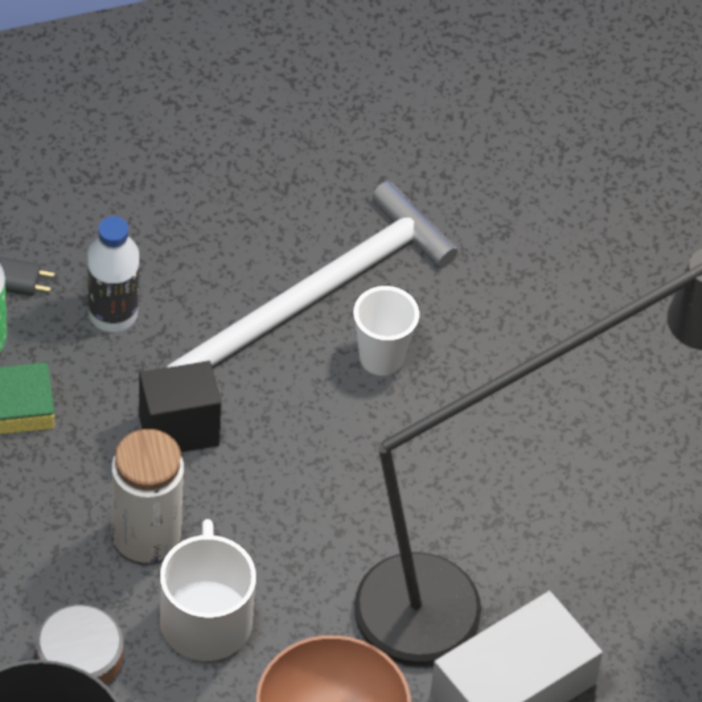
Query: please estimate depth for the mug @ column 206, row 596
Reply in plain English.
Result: It's about 3.97 m away.
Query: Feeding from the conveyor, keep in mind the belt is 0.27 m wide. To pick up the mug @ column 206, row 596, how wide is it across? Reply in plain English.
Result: That'd be about 0.09 m.
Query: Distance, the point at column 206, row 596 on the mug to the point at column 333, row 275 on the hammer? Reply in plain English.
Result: The distance is about 0.4 m.
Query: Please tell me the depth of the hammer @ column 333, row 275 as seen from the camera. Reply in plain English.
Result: It's roughly 4.16 m from the lens.
